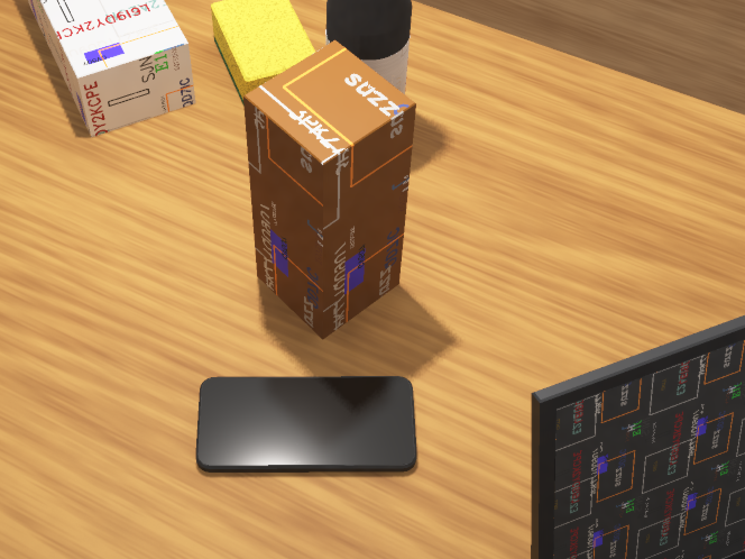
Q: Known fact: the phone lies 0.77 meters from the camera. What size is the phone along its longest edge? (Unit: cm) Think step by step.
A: Depth ≈ 77.0 cm (your figure)
Edge pixels: (198, 424), (414, 424)
Apparent span = 414 - 198 = 216 px
Focal length ≈ 1160 px
Actual span = depth * apparent span / focal length = 77.0 * 216 / 1160 = 14.3 cm
